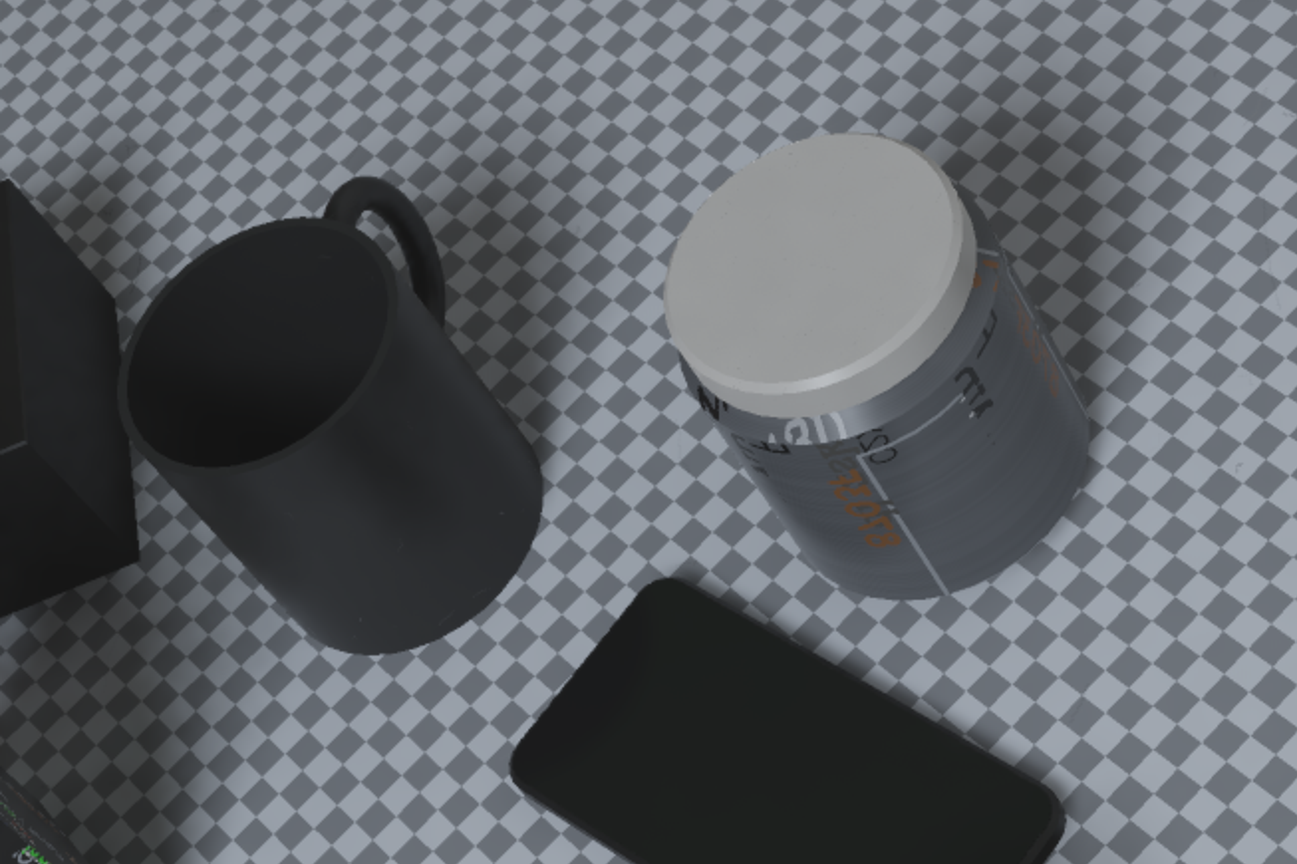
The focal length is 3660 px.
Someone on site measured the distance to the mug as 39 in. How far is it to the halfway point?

19.5 in

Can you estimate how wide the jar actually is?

approximately 3.4 in

